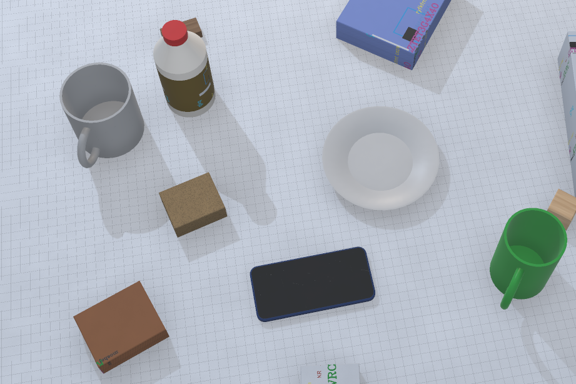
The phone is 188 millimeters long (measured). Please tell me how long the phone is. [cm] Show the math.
True size ≈ 18.8 cm (your figure)
No estimate is needed, so the answer is 18.8 cm.
